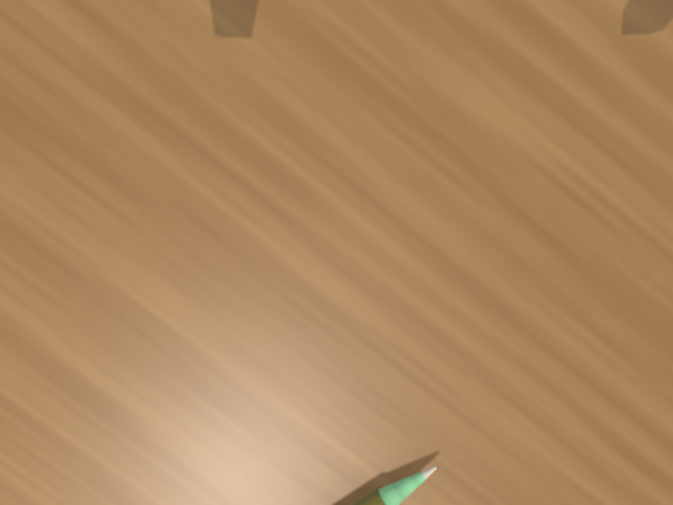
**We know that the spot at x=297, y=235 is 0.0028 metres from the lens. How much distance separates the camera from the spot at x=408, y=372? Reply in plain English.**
I'd estimate 0.225 metres.

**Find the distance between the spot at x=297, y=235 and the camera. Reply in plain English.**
About 0.216 metres, going by the photo. Is 0.0028 metres a typo?

